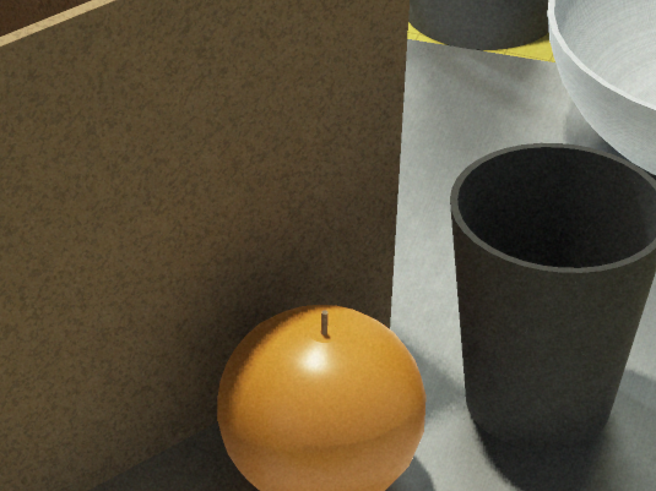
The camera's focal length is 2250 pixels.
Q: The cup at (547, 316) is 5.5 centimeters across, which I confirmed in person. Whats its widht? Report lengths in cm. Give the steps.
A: Actual size: about 5.5 cm, as given
There's nothing to calculate: the width is 5.5 cm.
